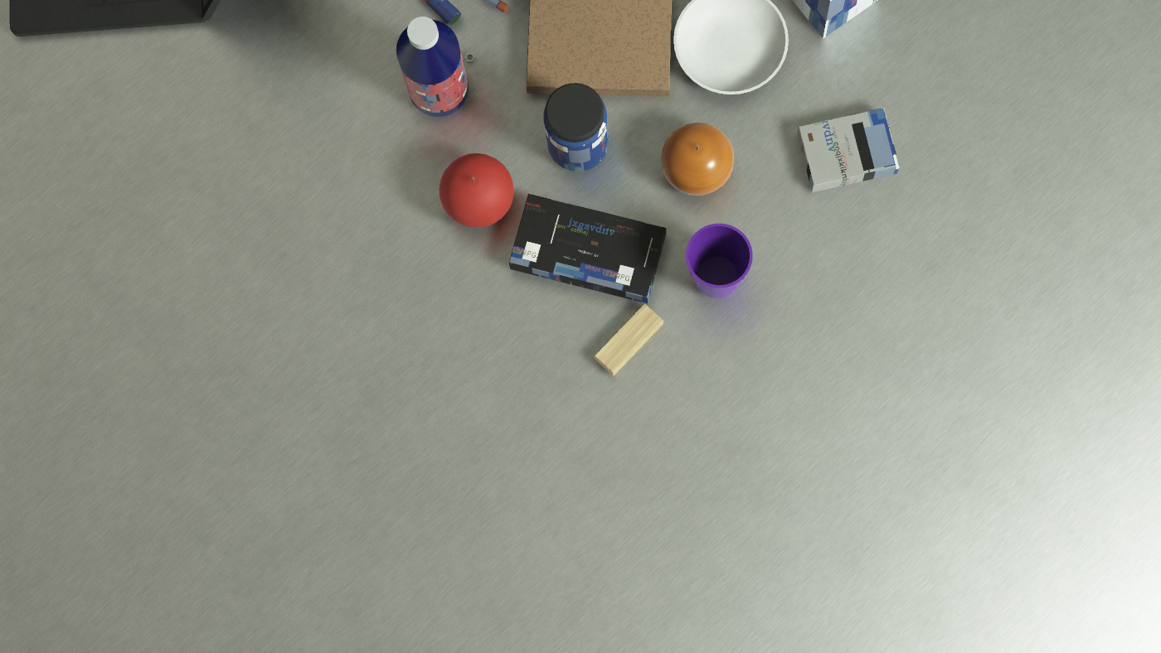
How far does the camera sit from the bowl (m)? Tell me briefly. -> The distance between the lens and the bowl is 2.57 meters.
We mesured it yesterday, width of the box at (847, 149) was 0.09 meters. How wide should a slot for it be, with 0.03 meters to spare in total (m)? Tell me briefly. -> Going by the figure you gave, it's 0.12 meters.
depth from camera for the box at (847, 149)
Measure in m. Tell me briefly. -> Relative to the camera, the box at (847, 149) sits at a depth of 2.41 meters.
